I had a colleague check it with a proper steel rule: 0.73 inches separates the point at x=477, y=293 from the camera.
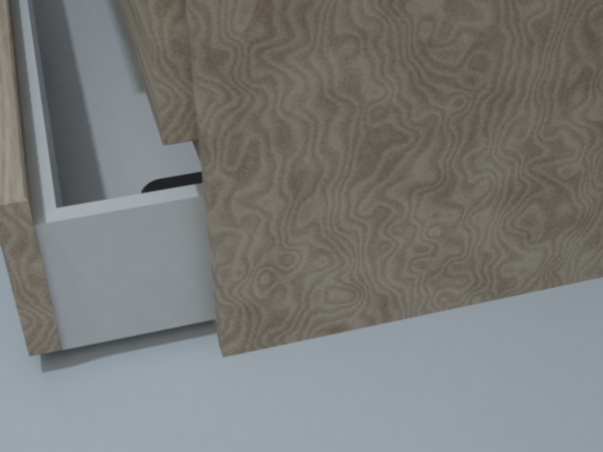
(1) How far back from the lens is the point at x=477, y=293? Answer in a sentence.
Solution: About 15.2 inches, going by the photo. Is 0.73 inches a typo?
